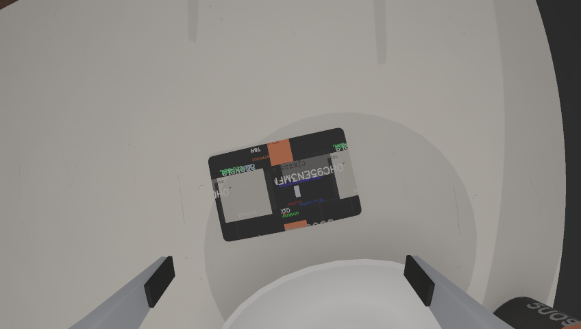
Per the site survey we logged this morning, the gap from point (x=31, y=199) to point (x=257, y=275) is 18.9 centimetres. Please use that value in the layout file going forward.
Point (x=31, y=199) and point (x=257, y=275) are 18.9 centimetres apart.
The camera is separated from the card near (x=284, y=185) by 16.2 centimetres.
